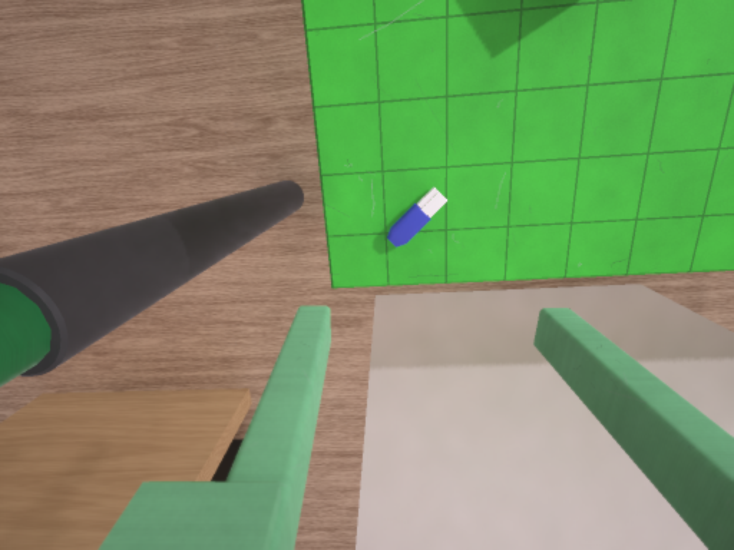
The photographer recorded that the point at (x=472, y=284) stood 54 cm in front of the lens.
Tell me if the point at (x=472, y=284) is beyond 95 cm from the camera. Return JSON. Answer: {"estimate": false}
